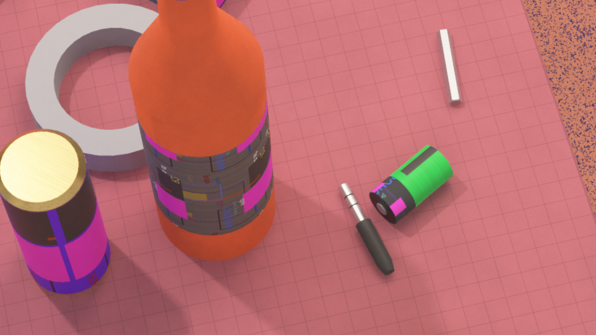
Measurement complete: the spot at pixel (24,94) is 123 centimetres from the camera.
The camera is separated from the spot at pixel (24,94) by 123 centimetres.
